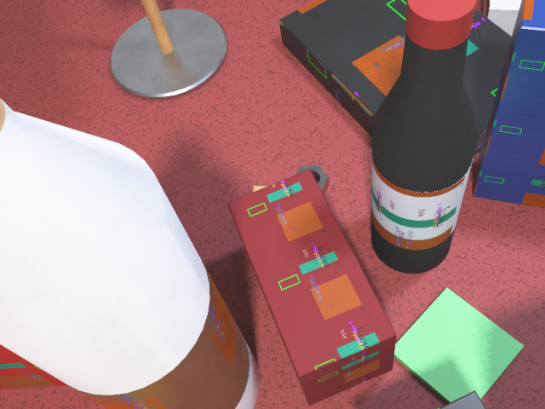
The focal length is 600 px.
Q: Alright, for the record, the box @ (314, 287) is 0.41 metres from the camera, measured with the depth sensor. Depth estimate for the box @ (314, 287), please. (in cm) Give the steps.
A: Distance = 41.0 cm (given)
So the depth is 41.0 cm.
